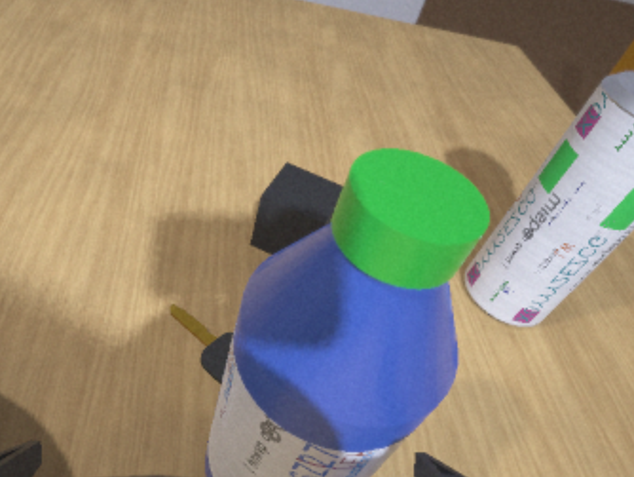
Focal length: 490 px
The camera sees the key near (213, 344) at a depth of 9 inches.
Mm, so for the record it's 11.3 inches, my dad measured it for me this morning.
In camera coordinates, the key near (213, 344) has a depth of 11.3 inches.
